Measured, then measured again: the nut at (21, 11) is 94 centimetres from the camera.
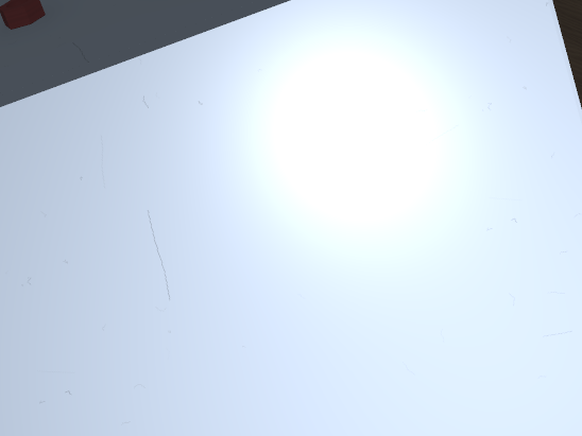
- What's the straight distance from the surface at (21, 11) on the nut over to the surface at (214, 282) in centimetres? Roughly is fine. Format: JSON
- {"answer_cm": 20}
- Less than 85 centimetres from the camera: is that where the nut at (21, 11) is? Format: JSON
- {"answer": false}
